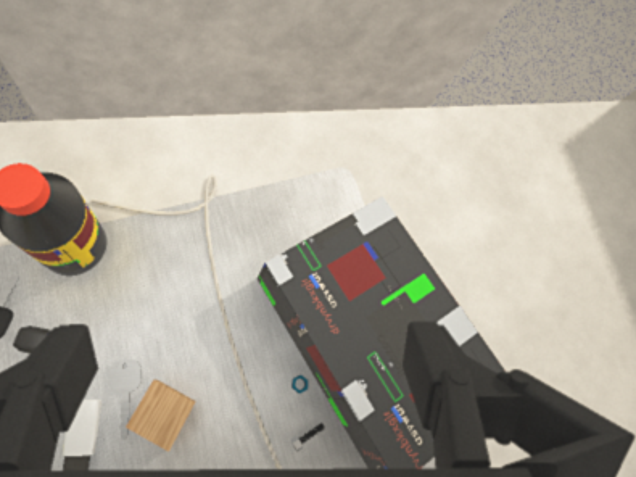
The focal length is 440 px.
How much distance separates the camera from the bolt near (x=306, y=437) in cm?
I'd say 37 cm.

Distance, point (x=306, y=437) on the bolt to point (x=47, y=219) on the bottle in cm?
They're about 26 cm apart.

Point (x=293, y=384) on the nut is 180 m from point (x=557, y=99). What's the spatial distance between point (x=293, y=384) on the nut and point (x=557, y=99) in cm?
That 180 m doesn't fit this picture. I'd estimate 185 cm.

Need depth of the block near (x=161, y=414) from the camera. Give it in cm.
Roughly 32 cm from the viewpoint.

